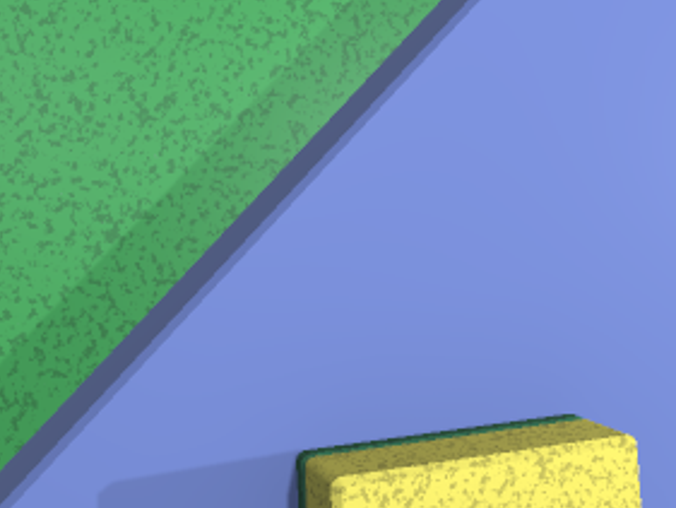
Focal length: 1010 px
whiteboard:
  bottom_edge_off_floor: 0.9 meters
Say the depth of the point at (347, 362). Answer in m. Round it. 0.28 meters
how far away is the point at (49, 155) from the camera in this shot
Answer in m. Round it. 1.08 meters
